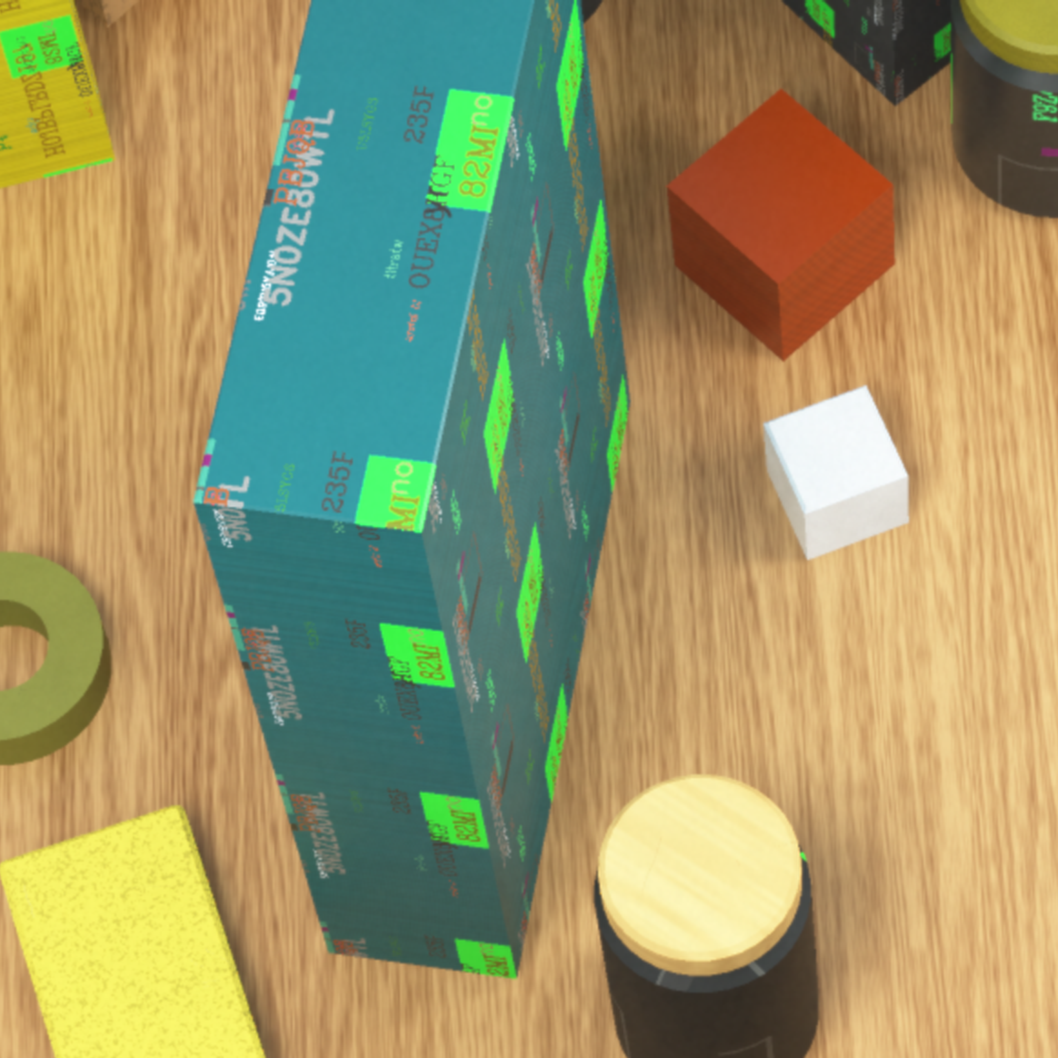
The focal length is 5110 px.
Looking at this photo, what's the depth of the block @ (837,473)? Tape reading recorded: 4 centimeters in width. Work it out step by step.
Physical size = 4.0 cm (as stated)
Edge pixels: (778, 494), (895, 450)
Size in pixels = sqrt((895 - 778)**2 + (494 - 450)**2) = 125 px
Depth = focal length * physical size / size in pixels = 5110 * 4.0 / 125 = 163.5 cm
